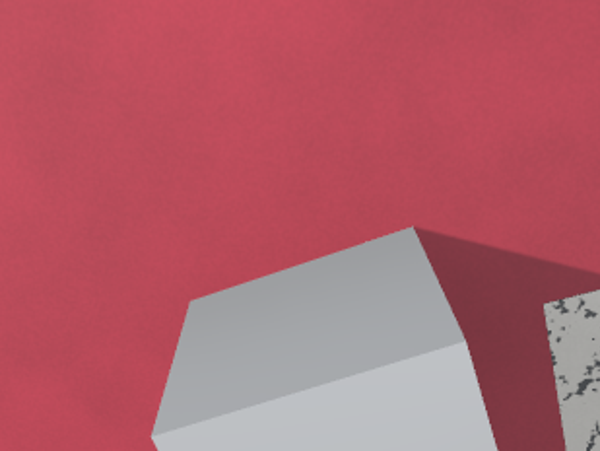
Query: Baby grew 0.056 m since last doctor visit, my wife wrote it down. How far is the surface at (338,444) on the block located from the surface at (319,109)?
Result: About 0.058 m.
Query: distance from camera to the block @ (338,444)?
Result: About 0.099 m from the camera.
